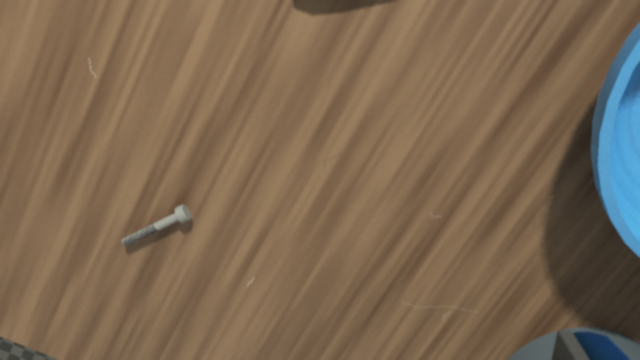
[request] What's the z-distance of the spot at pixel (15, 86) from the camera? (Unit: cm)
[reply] 16.5 cm
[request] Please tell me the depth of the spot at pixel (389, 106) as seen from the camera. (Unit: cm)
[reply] 16.9 cm
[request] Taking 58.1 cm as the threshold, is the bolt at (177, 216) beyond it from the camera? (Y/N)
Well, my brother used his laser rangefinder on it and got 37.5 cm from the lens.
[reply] N
